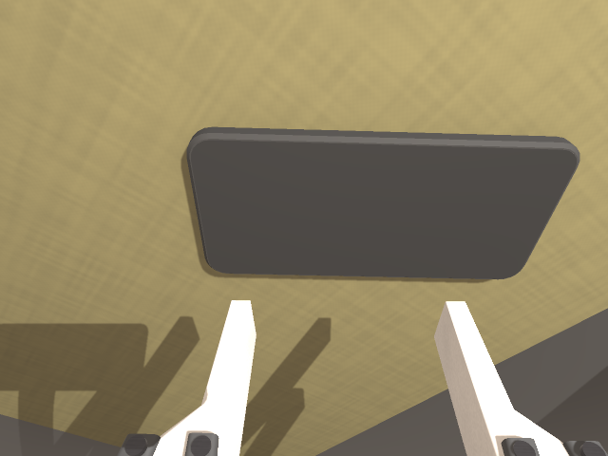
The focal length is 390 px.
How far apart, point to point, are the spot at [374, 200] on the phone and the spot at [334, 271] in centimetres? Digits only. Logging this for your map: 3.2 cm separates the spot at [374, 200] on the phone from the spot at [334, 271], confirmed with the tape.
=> 3.2
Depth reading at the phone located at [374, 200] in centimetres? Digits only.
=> 11.7
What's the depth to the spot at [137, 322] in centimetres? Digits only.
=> 16.5
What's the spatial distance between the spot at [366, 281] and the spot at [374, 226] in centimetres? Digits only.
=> 3.3
